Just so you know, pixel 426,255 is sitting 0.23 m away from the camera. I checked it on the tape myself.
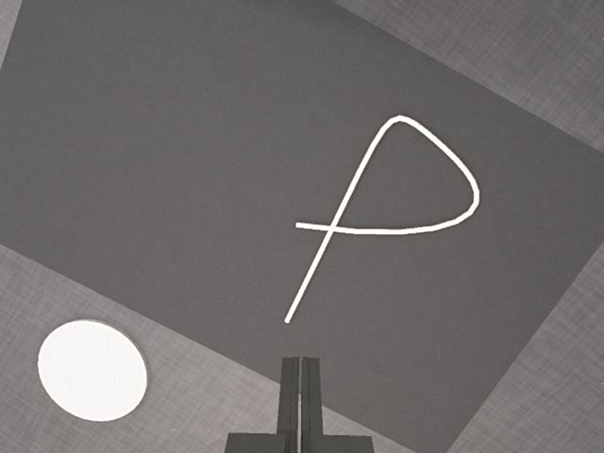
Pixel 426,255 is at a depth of 0.23 m.
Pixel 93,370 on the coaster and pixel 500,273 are 0.266 m apart.
